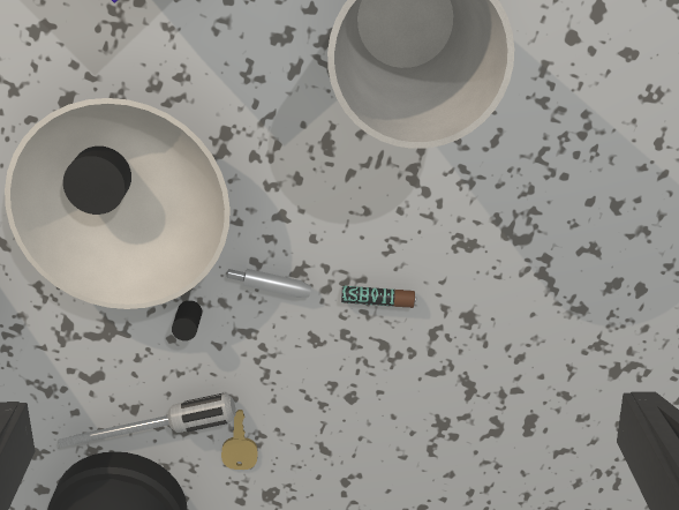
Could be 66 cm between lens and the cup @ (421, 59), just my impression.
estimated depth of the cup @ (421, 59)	52.2 cm.
